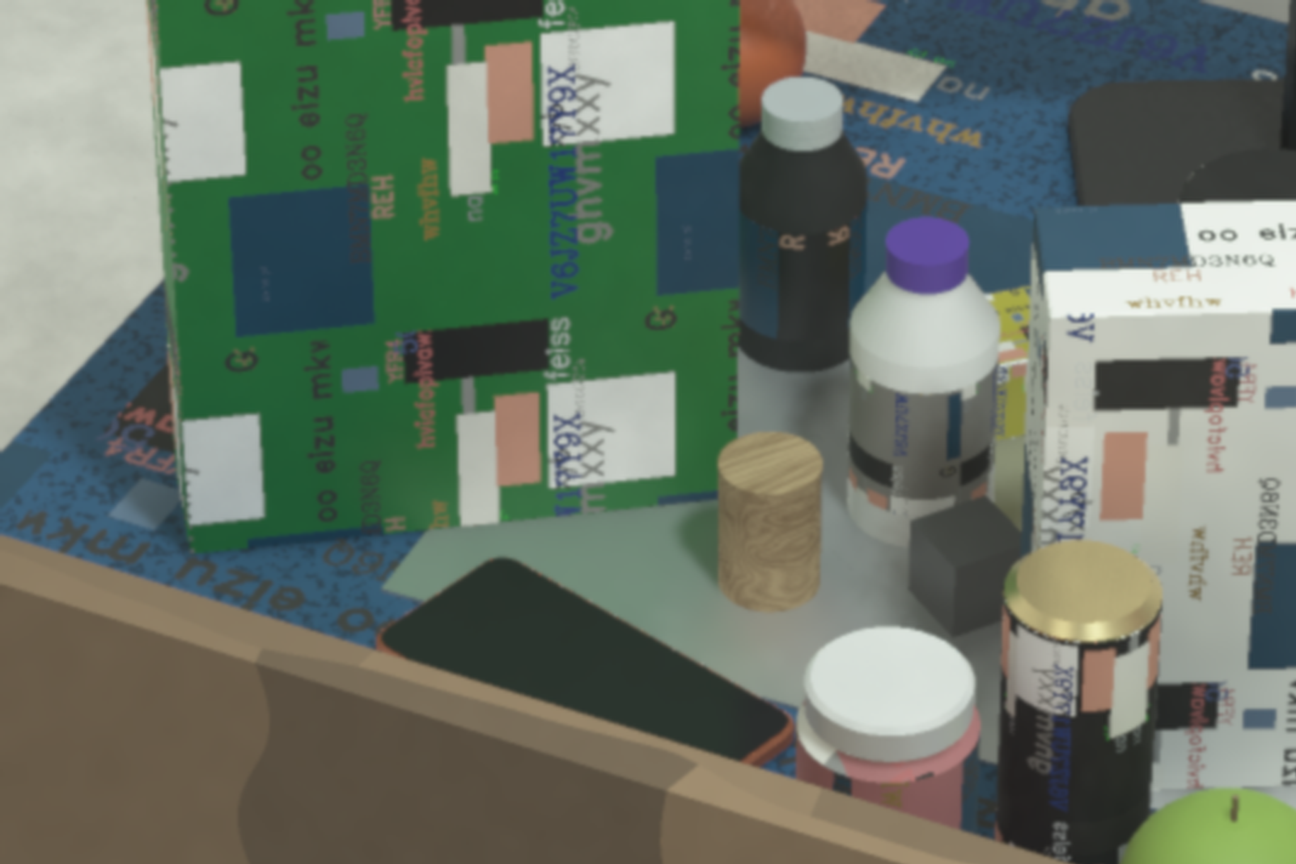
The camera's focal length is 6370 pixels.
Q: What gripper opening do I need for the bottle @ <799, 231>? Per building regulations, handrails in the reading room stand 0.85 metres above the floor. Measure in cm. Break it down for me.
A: Distance ≈ 240.9 cm
Edge pixels: (739, 225), (865, 225)
Size in pixels = 865 - 739 = 126 px
Real size = distance · size in pixels / focal length = 240.9 · 126 / 6370 = 4.8 cm
